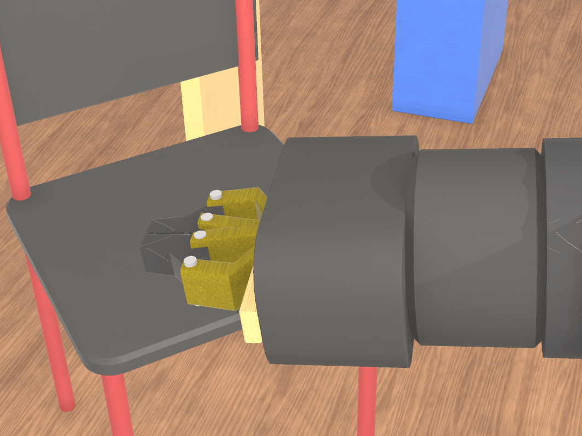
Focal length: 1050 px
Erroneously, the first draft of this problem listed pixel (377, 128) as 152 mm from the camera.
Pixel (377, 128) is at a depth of 2544 mm.
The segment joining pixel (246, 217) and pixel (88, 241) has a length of 1104 mm.
